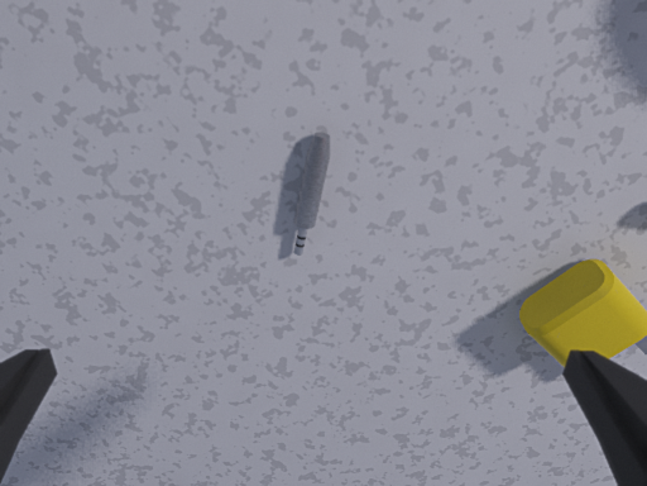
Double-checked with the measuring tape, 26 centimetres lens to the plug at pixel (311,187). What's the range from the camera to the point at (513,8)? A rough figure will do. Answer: About 23 centimetres.
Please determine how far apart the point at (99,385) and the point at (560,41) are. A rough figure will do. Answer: About 31 centimetres.
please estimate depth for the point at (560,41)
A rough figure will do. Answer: About 24 centimetres.
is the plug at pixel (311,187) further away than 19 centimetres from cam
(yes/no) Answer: Yes.
